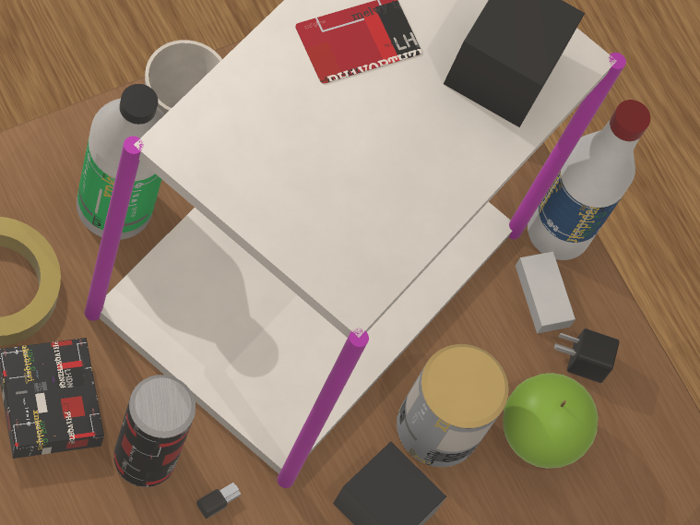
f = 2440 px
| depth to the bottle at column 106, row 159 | 6.6 feet |
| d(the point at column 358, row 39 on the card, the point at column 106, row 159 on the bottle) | 0.8 feet |
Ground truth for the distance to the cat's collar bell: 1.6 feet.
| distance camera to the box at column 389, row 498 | 6.7 feet |
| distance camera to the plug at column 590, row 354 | 7 feet |
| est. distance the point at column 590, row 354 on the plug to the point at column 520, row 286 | 0.3 feet |
